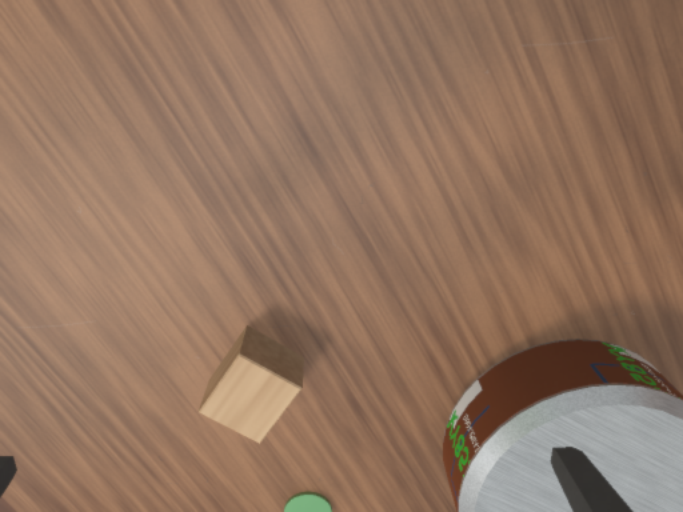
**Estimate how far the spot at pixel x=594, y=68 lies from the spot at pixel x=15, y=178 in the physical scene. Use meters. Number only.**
0.173

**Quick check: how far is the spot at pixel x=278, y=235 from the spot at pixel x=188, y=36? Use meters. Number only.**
0.063

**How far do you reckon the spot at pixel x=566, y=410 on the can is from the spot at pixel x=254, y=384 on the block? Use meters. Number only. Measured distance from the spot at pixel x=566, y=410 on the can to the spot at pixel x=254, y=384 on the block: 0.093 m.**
0.093

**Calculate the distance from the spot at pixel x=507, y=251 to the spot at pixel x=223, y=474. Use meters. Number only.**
0.132

